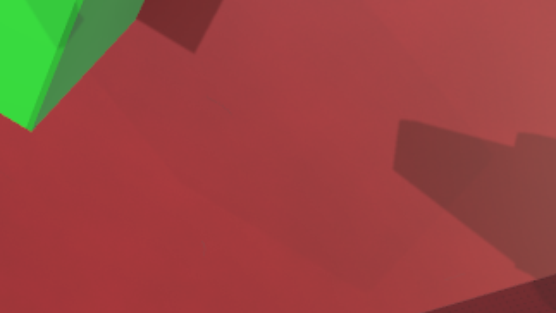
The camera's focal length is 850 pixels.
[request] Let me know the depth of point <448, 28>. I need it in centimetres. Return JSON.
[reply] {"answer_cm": 21.2}
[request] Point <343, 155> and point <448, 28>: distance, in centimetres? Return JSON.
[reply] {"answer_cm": 5.1}
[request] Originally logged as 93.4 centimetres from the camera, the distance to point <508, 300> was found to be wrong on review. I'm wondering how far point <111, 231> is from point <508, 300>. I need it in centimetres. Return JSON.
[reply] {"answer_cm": 115.4}
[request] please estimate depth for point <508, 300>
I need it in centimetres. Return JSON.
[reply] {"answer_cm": 134.9}
